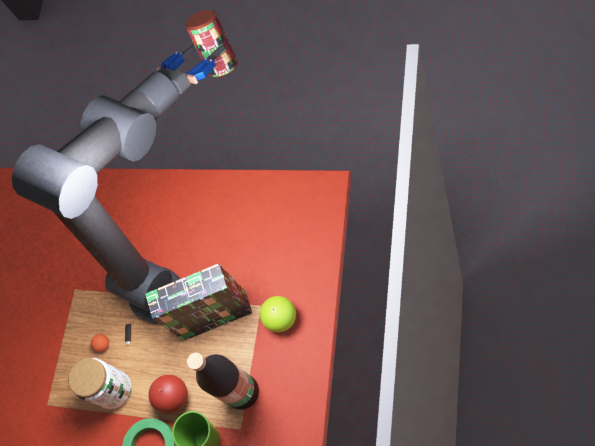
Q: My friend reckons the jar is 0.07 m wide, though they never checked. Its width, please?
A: About 0.08 m
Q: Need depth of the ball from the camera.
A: About 1.96 m
